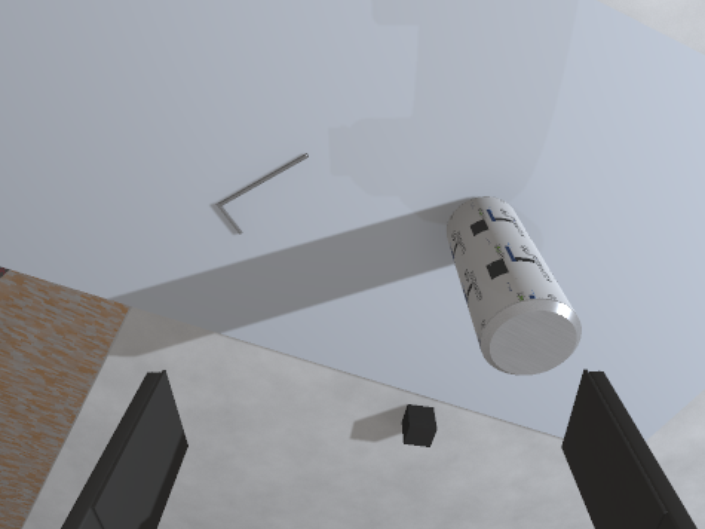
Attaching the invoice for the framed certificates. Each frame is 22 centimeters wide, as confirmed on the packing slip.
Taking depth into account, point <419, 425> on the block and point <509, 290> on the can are 25 centimeters apart.
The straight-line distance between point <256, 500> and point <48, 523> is 27 centimeters.
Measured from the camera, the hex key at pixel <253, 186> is 35 centimeters away.
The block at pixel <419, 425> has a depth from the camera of 46 centimeters.
